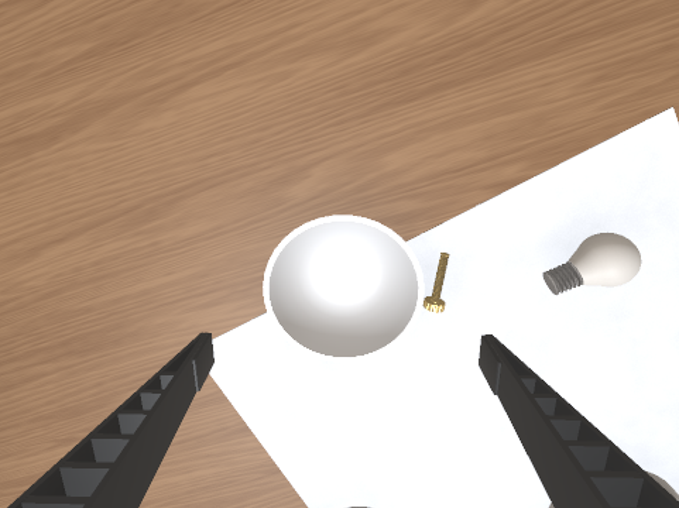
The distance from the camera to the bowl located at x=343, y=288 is 0.23 m.
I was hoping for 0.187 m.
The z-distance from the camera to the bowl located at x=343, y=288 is 0.23 m.
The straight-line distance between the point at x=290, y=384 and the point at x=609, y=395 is 0.199 m.
